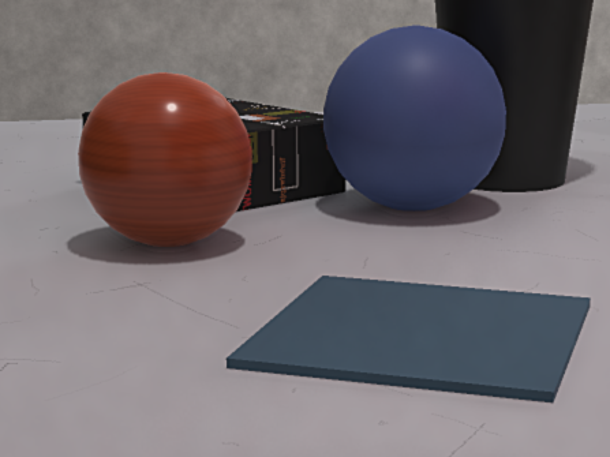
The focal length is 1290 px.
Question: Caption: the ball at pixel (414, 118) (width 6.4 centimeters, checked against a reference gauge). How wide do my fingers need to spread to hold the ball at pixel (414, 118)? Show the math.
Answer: Actual span = 6.4 cm (as stated)
Answer: 6.4 cm
